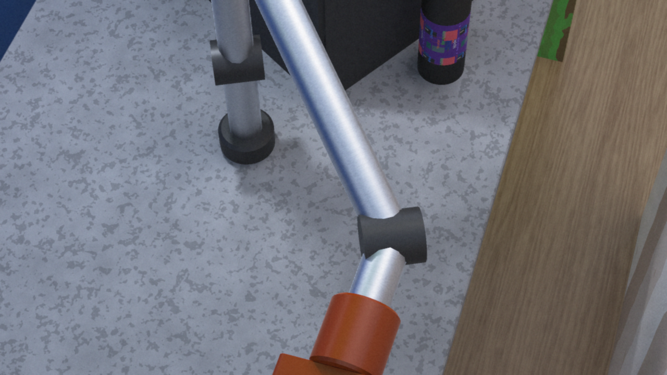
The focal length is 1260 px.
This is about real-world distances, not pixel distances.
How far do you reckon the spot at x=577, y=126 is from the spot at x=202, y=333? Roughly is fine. Approximately 49 in
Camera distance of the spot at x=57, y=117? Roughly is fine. Approximately 62 in
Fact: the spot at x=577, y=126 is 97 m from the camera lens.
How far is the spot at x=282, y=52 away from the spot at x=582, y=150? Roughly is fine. Approximately 54 in
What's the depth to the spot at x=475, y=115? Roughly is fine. Approximately 62 in
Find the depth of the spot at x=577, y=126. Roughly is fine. I think there's been a mix-up: it looks like 97 in, not 97 m.
